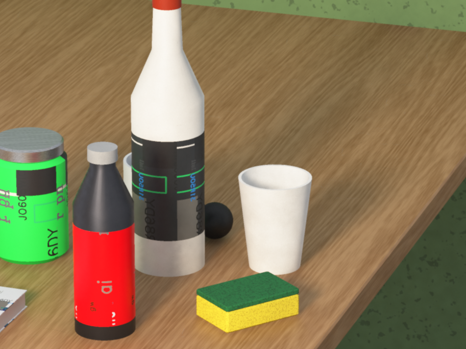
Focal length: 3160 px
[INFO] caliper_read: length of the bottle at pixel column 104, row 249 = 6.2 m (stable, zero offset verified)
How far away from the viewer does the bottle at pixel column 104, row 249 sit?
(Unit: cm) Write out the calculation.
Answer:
6.2 m can't be right, so I'll go by the picture.
Real size ≈ 20.0 cm
Edge pixels: (102, 142), (105, 340)
Size in pixels = sqrt((105 - 102)^2 + (340 - 142)^2) = 198 px
Depth = focal length * real size / size in pixels = 3160 * 20.0 / 198 = 319.2 cm
